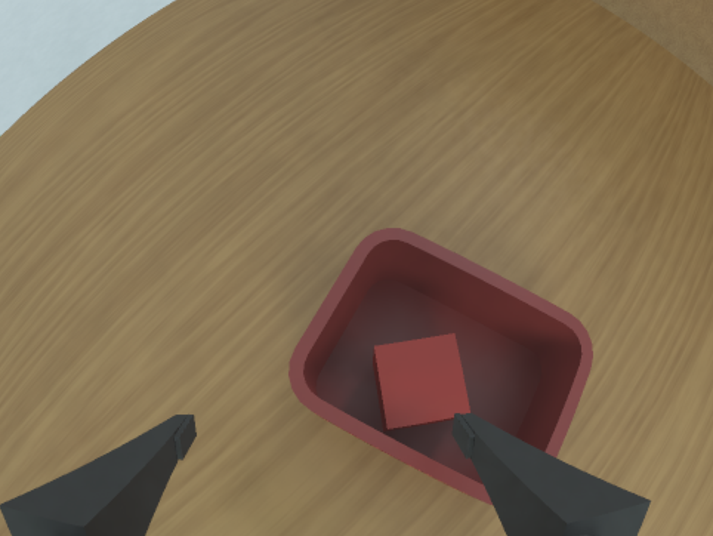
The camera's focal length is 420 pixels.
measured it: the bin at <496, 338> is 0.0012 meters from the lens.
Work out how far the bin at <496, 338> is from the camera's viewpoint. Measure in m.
I think there's been a mix-up: it looks like 0.232 meters, not 0.0012 meters.
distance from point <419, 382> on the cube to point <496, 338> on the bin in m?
0.071 meters
